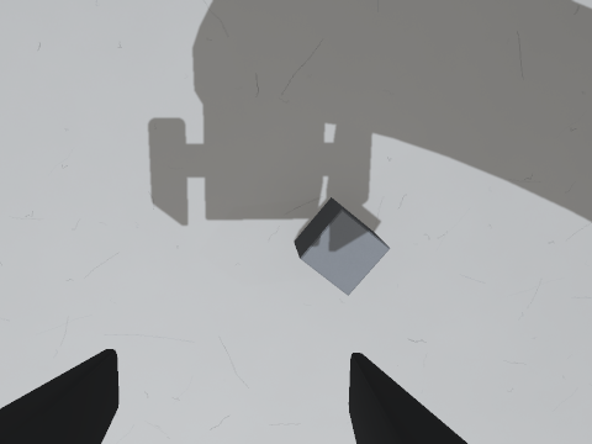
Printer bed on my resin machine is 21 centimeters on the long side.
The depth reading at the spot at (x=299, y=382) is 27 centimeters.
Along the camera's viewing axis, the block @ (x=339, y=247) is 22 centimeters out.
